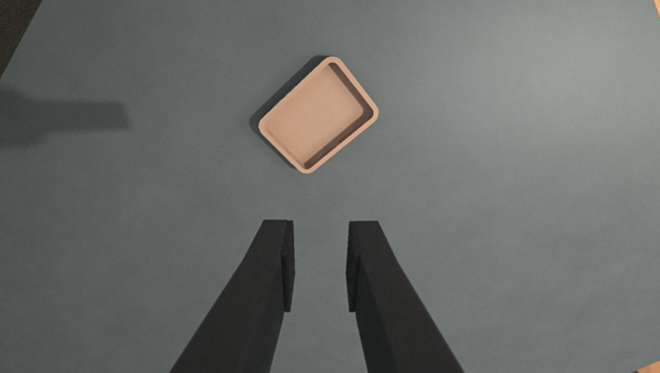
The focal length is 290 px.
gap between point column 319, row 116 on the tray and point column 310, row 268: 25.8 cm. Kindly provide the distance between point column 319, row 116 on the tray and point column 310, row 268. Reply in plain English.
Point column 319, row 116 on the tray and point column 310, row 268 are 25.8 cm apart.
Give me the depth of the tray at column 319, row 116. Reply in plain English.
The distance from the camera to the tray at column 319, row 116 is 37 cm.
